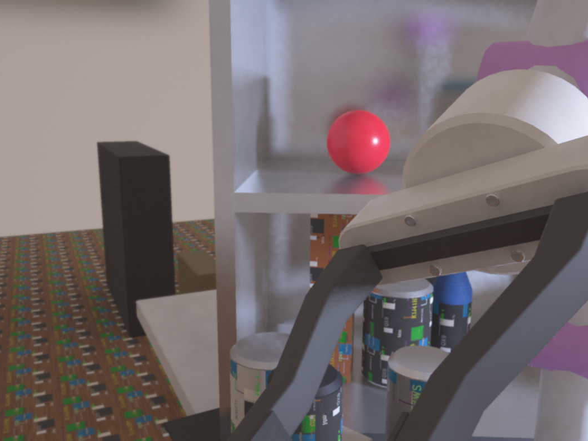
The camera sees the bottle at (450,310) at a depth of 656 mm.
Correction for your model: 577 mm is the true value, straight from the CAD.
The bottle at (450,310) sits 577 mm from the camera.
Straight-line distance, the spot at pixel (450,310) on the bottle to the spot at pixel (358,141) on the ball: 203 mm.
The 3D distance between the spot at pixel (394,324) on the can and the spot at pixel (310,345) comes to 373 mm.
